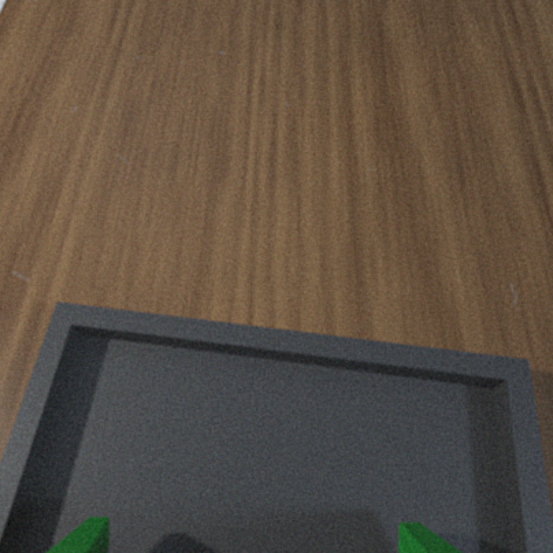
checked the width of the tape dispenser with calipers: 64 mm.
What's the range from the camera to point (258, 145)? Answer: The distance from the camera to point (258, 145) is 232 mm.
